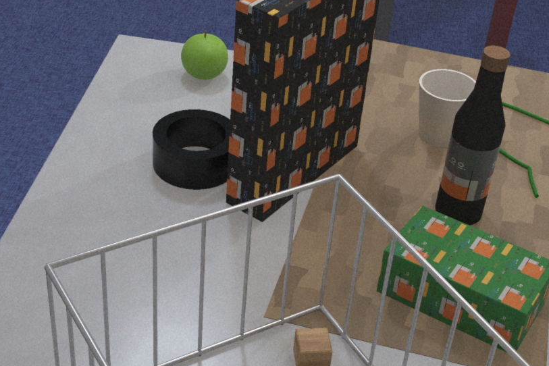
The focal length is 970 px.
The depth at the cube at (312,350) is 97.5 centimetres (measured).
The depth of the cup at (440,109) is 128.8 centimetres.
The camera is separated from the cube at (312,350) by 97.5 centimetres.
